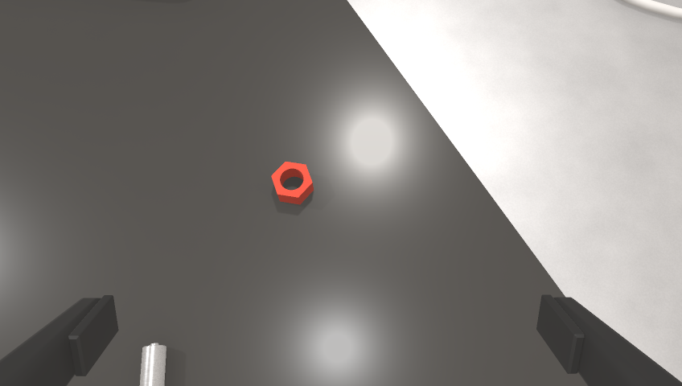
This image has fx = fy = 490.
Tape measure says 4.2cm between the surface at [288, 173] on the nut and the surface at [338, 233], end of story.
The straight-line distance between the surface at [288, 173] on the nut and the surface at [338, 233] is 4.2cm.
